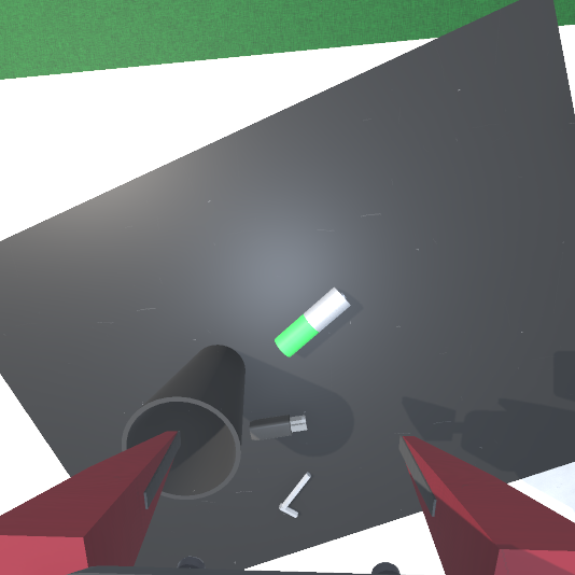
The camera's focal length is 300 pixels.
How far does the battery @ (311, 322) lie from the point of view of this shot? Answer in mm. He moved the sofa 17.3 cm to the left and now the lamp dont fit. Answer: 248
